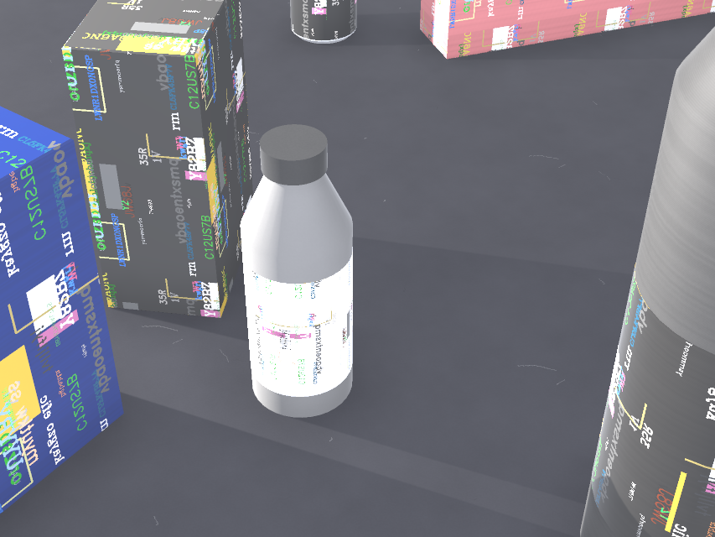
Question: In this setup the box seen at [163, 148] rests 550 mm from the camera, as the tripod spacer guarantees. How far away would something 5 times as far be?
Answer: That comes to 2750 mm.

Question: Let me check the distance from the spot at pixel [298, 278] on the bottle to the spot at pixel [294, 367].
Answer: 56 mm

